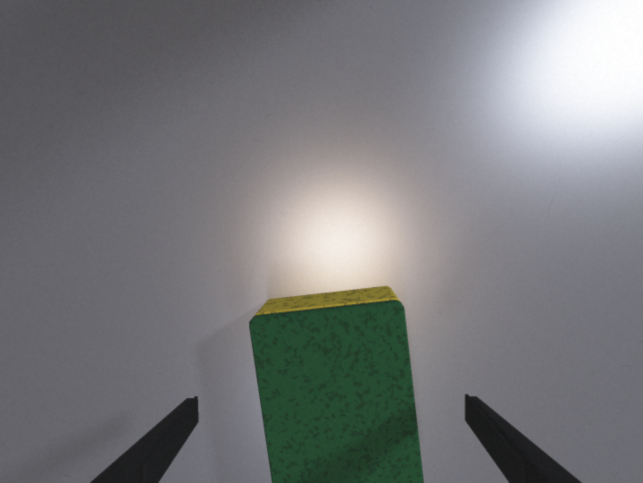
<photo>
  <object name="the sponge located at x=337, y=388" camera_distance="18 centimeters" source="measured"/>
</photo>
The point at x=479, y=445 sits 22 centimeters from the camera.
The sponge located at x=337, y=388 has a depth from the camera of 18 centimeters.
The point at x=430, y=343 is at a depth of 22 centimeters.
